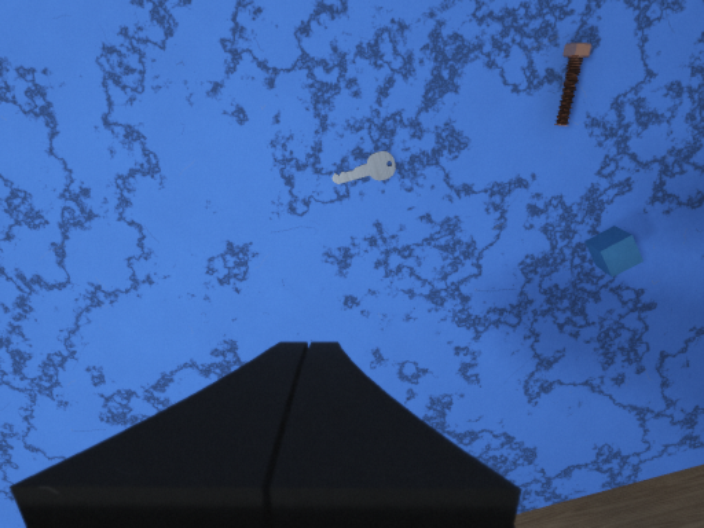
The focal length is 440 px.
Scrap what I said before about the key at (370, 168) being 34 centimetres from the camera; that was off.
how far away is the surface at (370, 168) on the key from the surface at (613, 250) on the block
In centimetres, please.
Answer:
18.9 centimetres.
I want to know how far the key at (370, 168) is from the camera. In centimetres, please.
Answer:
32.5 centimetres.
